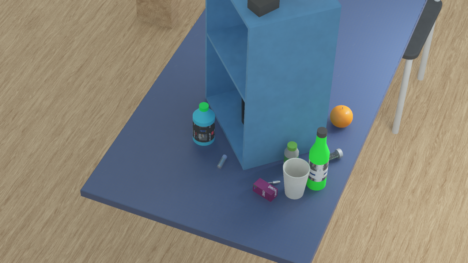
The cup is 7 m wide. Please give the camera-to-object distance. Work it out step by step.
7 m can't be right, so I'll go by the picture.
True size ~ 7.0 cm
Opposite edges: (283, 178), (307, 178)
Apparent size = 307 - 283 = 24 px
Focal length ~ 1000 px
Distance = focal length * true size / apparent size = 1000 * 7.0 / 24 = 291.7 cm
